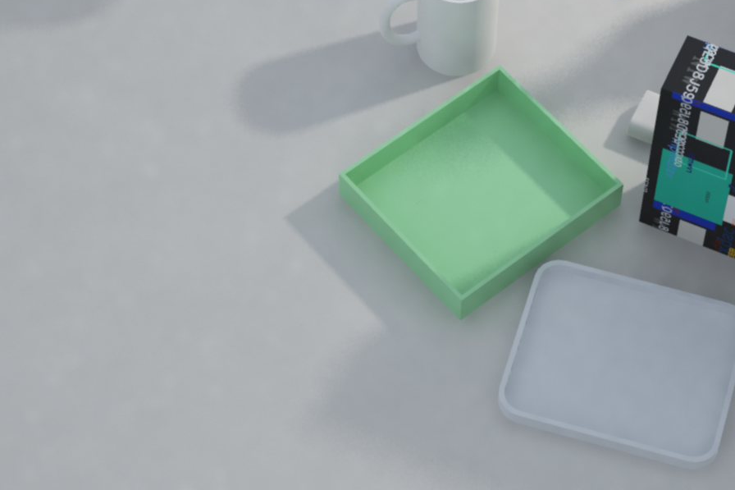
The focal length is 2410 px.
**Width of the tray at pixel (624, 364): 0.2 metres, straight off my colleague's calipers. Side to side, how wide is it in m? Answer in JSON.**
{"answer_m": 0.2}

